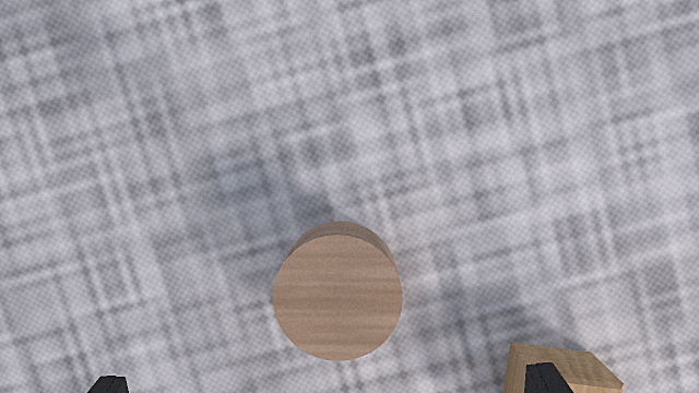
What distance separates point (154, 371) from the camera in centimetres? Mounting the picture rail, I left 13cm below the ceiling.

21.5cm

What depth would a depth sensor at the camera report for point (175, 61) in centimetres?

20.2cm

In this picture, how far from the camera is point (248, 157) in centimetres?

20.5cm

